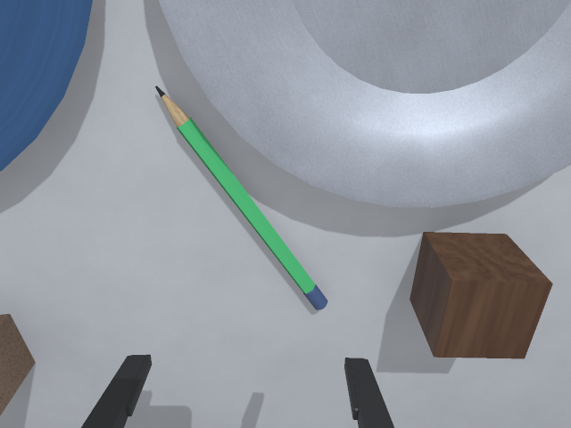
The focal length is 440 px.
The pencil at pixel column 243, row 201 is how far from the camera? Roughly 21 centimetres.
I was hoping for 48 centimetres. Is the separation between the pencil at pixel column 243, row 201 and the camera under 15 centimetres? no
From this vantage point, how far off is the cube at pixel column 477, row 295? The cube at pixel column 477, row 295 sits about 19 centimetres away.
